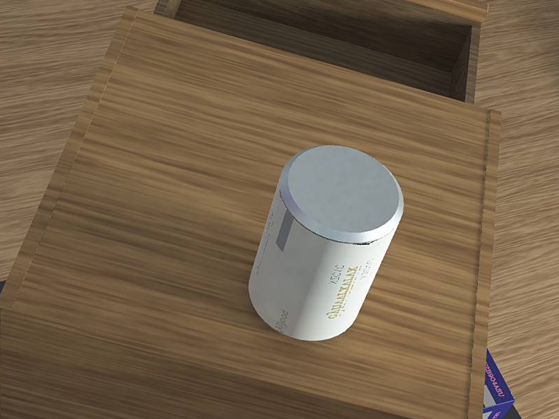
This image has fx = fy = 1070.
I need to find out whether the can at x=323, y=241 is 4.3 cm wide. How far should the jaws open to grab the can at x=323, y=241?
About 7.1 cm
